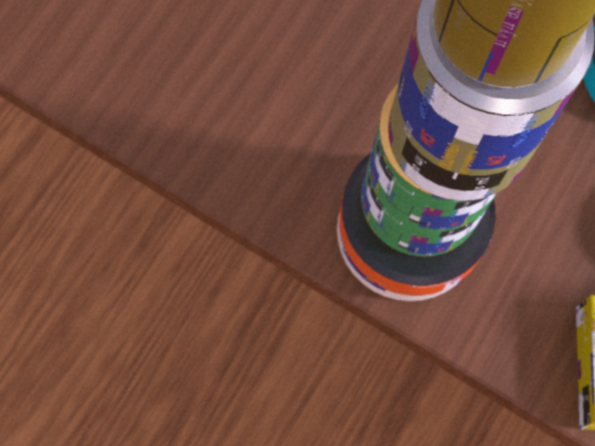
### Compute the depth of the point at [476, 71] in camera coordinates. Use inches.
18 in

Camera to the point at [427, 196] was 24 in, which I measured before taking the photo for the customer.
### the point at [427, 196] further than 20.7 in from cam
yes

